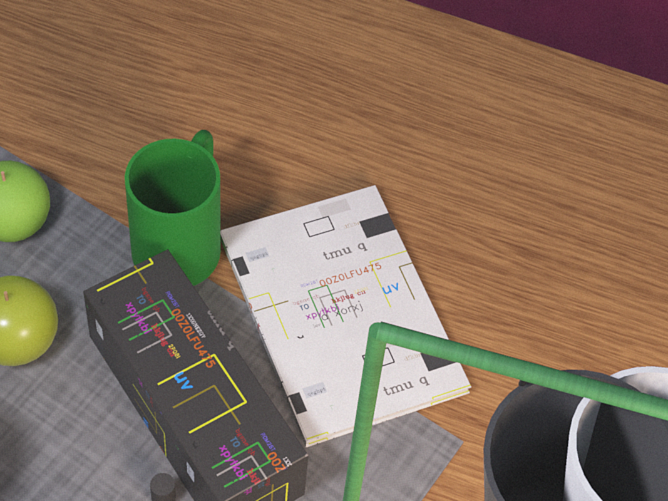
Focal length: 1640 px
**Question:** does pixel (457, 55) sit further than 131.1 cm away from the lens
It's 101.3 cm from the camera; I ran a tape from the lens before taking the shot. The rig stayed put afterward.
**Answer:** No.

